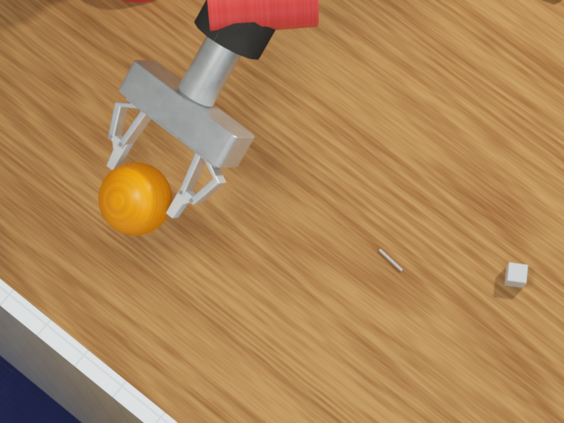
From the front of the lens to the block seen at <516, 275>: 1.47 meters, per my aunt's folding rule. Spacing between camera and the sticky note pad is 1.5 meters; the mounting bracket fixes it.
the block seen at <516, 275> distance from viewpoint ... 1.47 meters.
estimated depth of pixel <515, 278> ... 1.47 meters.
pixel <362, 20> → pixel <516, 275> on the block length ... 0.34 meters.
